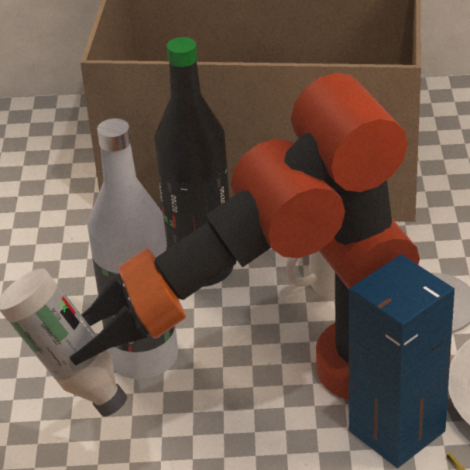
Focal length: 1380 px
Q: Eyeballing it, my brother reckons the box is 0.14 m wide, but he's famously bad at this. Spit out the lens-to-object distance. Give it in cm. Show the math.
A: Real size ≈ 9.6 cm
Edge pixels: (349, 361), (449, 361)
Size in the image = 449 − 349 = 100 px
Distance = focal length × real size ÷ size in the image = 1380 × 9.6 ÷ 100 = 132.5 cm
